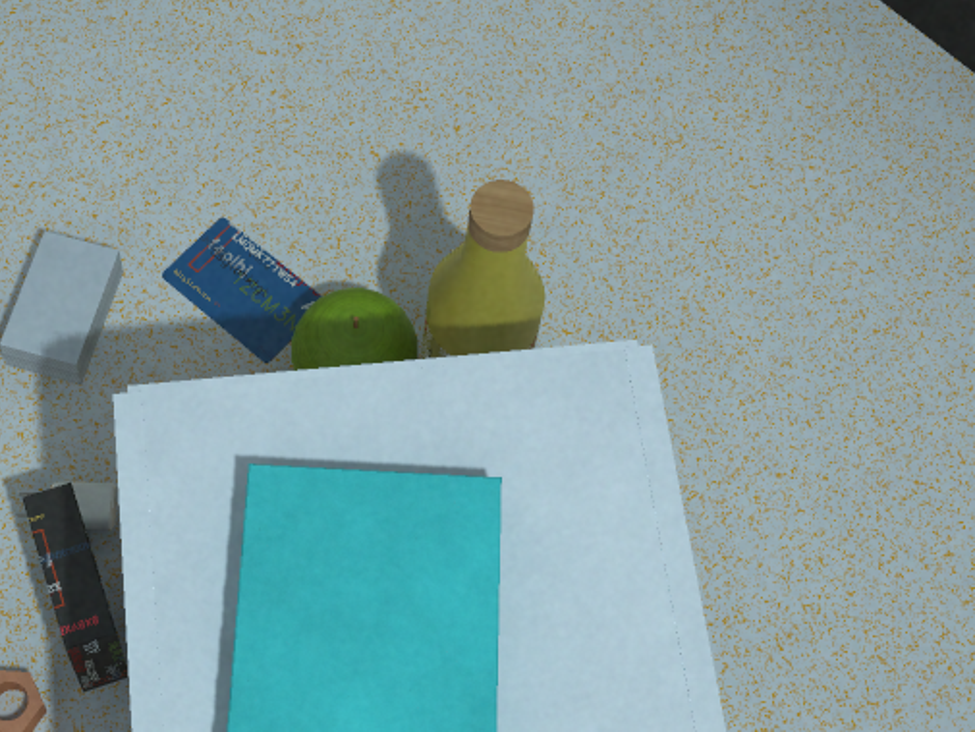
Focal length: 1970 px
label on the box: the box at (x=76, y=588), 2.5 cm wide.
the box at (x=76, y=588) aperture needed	2.5 cm
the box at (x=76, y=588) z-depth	99.4 cm
